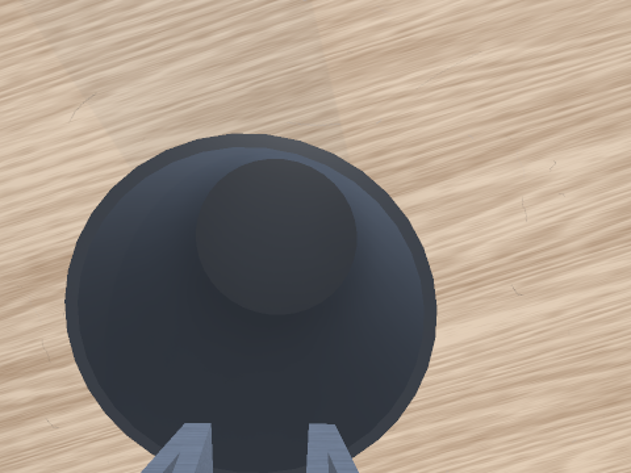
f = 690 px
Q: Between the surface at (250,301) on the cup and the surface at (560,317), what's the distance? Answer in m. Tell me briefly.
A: Straight line: 0.109 m.
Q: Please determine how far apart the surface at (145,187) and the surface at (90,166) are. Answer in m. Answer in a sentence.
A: I'd say 0.081 m.
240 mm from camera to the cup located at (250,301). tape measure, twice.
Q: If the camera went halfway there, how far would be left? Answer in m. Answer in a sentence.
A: That would be 0.12 m.
